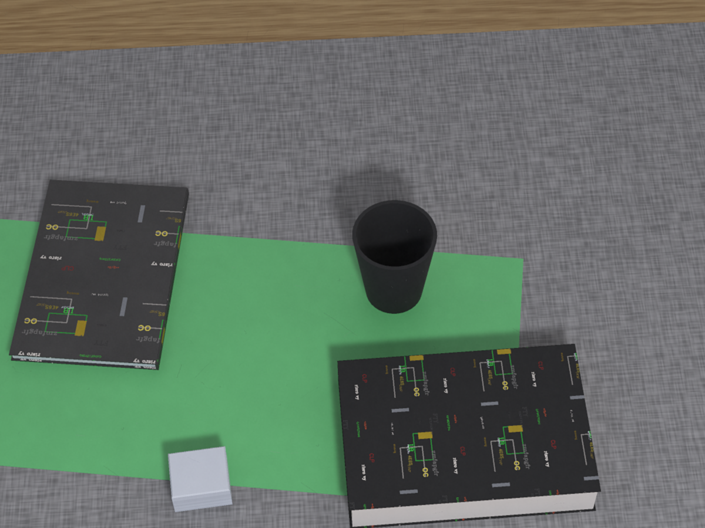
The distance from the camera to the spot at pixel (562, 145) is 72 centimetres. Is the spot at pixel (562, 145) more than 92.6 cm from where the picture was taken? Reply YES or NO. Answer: NO
